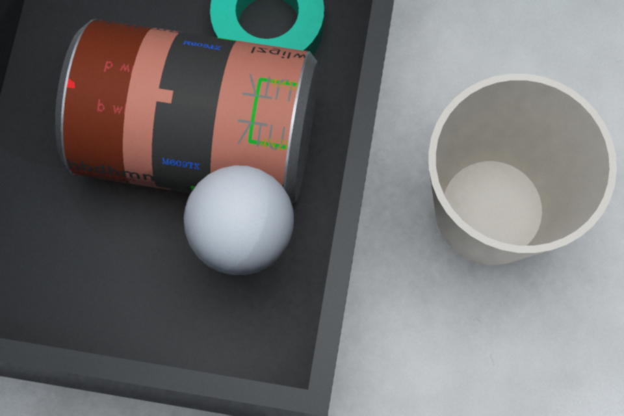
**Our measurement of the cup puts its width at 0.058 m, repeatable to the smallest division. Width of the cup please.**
0.058 m

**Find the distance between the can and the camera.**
0.334 m

